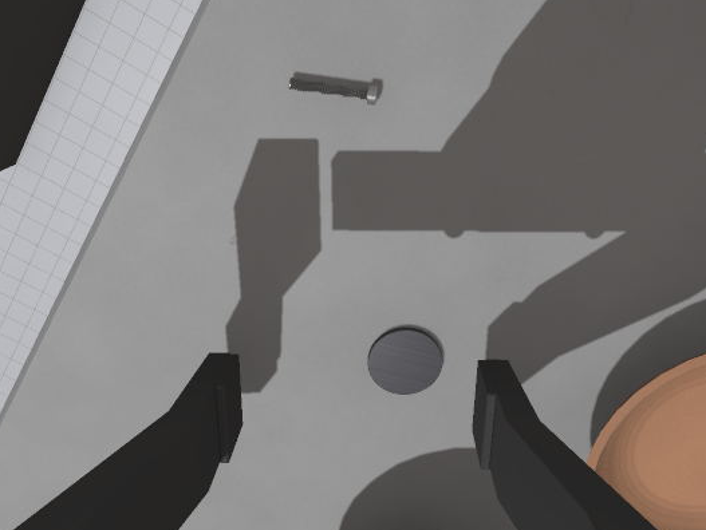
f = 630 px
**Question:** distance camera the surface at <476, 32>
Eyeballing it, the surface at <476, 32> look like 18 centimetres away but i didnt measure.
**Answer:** ~15 centimetres.

